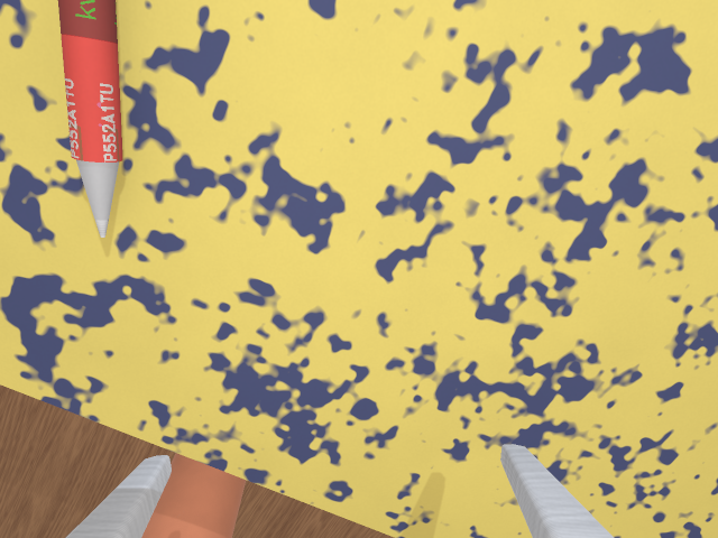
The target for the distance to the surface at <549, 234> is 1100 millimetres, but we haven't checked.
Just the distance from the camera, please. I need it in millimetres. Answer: 120 millimetres
